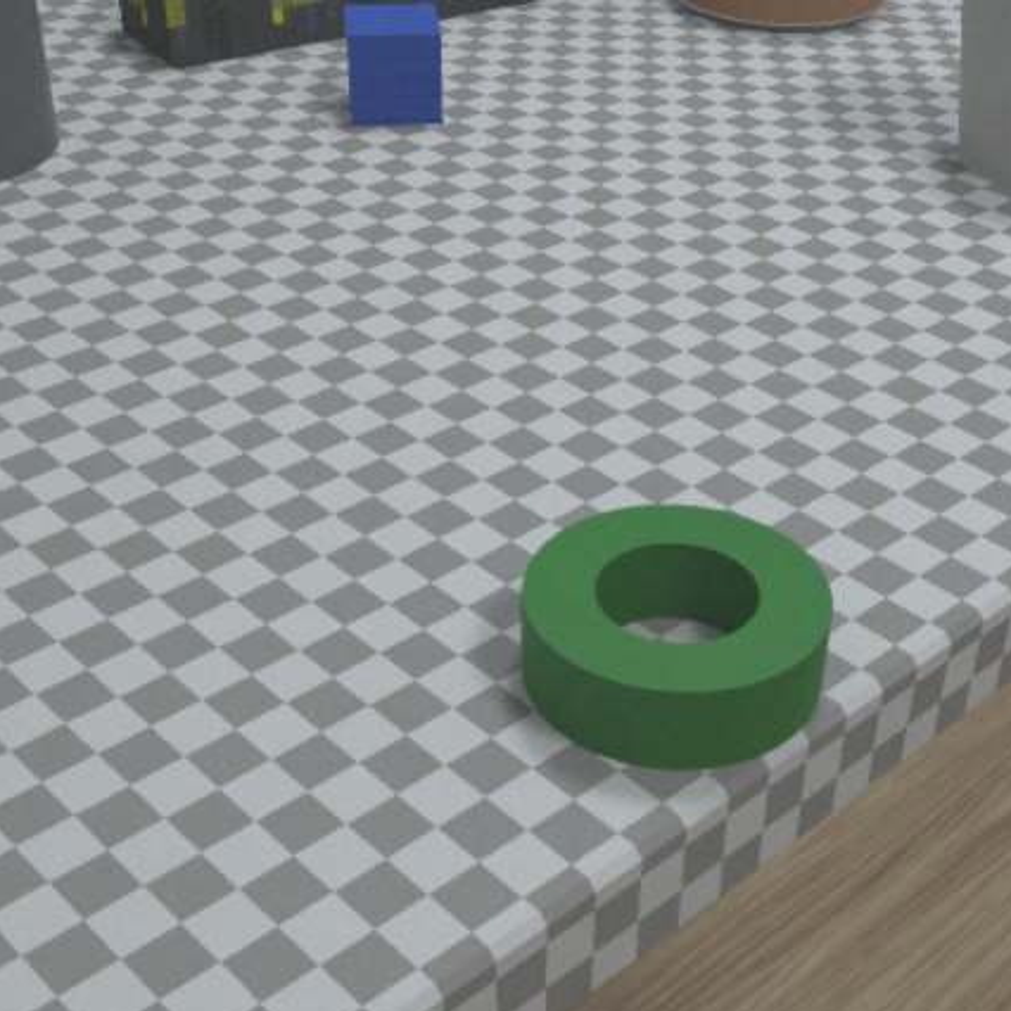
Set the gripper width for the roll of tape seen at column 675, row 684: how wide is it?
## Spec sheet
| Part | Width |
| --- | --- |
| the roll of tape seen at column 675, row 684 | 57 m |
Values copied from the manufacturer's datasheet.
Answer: It looks closer to 57 mm, so I'd double-check that 57 m.
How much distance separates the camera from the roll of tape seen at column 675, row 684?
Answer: 304 mm
